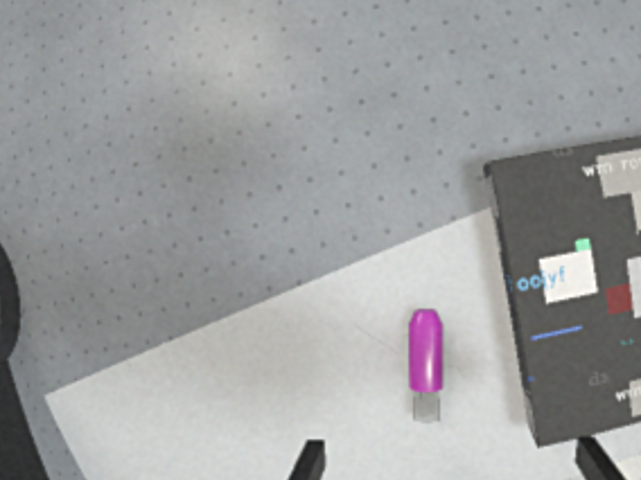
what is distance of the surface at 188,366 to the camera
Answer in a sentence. The surface at 188,366 sits 0.243 m from the camera.
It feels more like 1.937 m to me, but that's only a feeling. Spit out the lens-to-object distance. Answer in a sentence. Along the camera's viewing axis, the surface at 188,366 is 0.243 m out.
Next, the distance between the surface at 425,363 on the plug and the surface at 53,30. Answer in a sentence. Measured point to point, the surface at 425,363 on the plug and the surface at 53,30 are 0.272 m apart.
